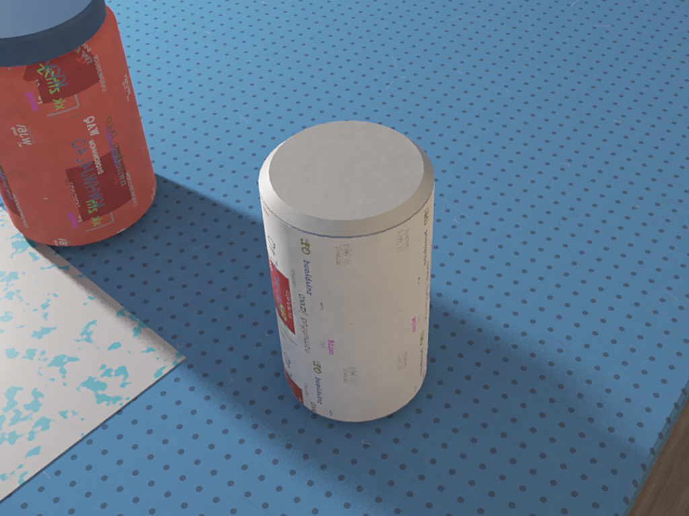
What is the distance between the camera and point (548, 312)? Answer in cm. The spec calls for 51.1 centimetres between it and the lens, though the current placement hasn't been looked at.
44.3cm
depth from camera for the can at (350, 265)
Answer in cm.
32.6cm
